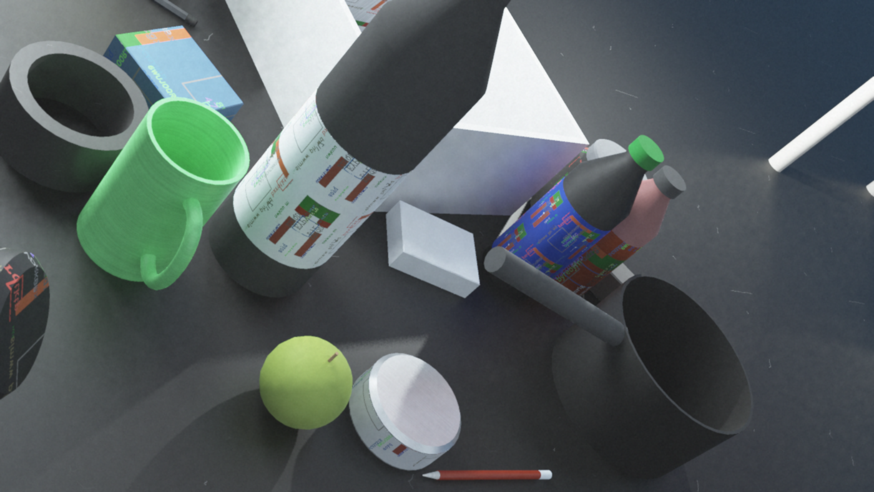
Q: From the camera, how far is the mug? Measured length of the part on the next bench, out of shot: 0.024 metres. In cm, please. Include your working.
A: Physical span ≈ 13.2 cm
Edges: (110, 273), (218, 112)
Span in pixels = sqrt((218 - 110)^2 + (273 - 112)^2) = 194 px
Focal length ≈ 1000 px
Depth = focal length * physical span / span in pixels = 1000 * 13.2 / 194 = 68.0 cm
